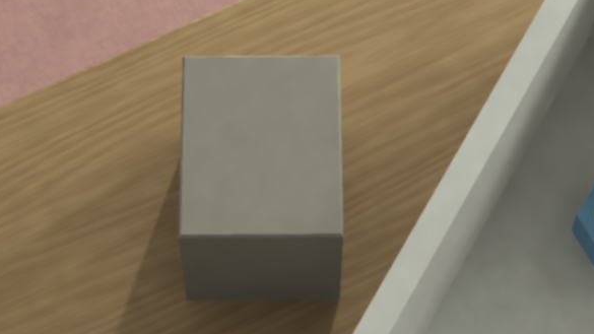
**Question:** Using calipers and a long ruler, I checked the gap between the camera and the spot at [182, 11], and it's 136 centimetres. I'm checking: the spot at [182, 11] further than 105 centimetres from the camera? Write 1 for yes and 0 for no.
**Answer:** 1

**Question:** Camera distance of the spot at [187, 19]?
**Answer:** 136 centimetres

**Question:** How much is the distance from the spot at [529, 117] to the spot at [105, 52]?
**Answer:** 89 centimetres

